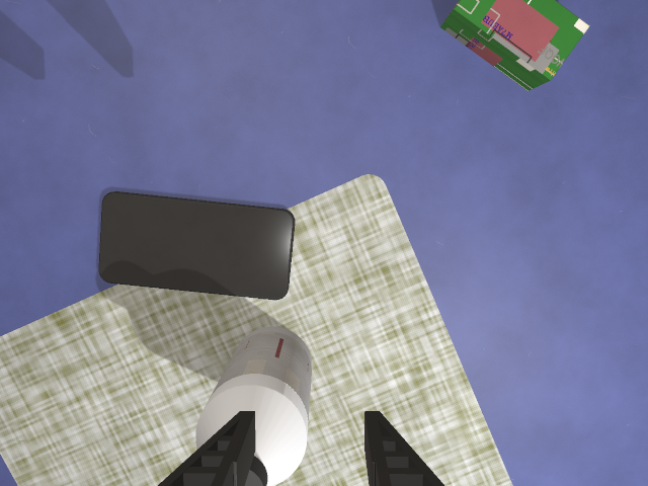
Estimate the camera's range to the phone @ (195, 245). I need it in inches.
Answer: 15.5 inches.
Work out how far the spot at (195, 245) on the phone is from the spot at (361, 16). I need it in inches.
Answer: 9 inches.
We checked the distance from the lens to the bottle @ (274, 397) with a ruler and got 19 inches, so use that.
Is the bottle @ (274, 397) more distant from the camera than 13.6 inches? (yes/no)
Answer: Yes.
